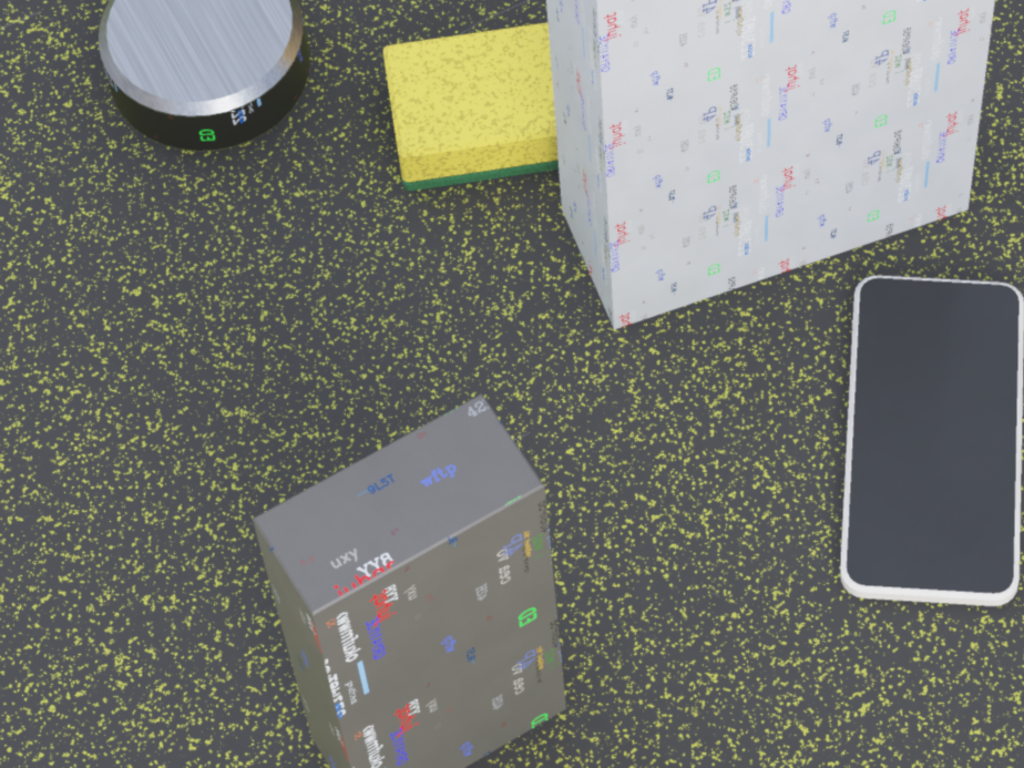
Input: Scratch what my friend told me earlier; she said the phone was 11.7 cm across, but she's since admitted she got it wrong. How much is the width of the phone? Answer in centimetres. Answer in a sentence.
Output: The width of the phone is 6.8 cm.
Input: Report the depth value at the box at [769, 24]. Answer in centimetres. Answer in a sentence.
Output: The box at [769, 24] is at a depth of 116.7 cm.
